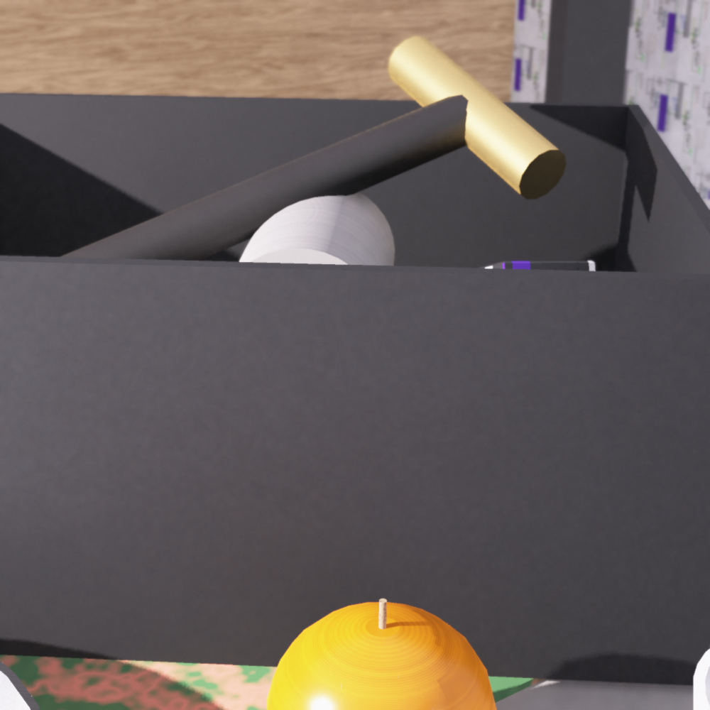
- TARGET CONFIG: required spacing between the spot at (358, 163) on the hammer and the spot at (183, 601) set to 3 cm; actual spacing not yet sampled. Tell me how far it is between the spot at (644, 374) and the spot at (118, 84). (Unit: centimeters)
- Measured in 3D, the distance from the spot at (644, 374) to the spot at (118, 84) is 388 cm.
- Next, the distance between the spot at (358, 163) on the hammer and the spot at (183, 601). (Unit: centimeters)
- A straight line from the spot at (358, 163) on the hammer to the spot at (183, 601) would be 21.2 cm long.
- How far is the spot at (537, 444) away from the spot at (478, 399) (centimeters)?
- In the real scene, the spot at (537, 444) and the spot at (478, 399) are separated by 2.8 cm, point to point.
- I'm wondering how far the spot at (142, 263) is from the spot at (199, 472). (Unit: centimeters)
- From the spot at (199, 472) to the spot at (142, 263) it is 8.4 cm.
